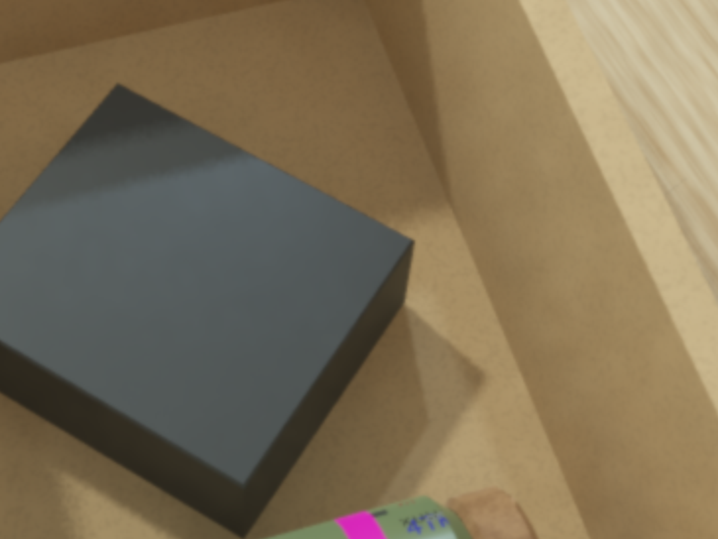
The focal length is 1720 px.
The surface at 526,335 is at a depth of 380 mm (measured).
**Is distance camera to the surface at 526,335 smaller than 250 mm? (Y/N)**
N.

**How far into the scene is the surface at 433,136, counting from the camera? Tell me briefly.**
412 mm.

